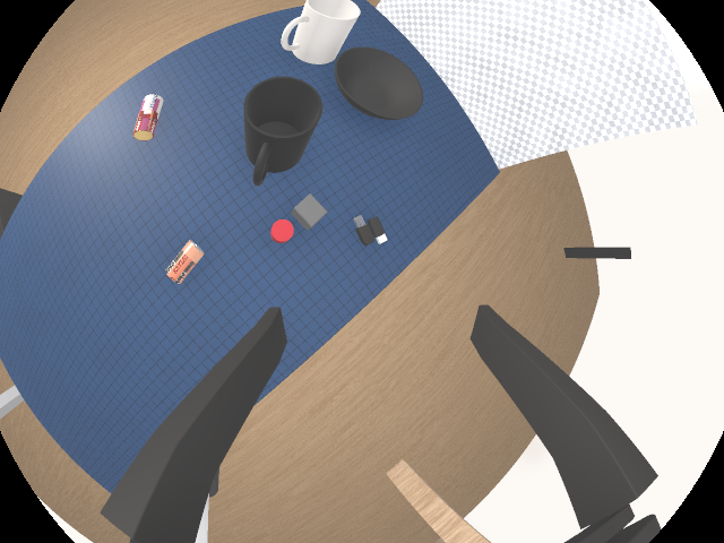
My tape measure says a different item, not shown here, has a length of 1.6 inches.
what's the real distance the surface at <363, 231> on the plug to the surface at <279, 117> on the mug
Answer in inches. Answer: roughly 8 inches
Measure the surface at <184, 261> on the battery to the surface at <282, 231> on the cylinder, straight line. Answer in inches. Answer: roughly 5 inches
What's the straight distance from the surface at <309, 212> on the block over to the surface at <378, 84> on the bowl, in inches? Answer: roughly 11.2 inches
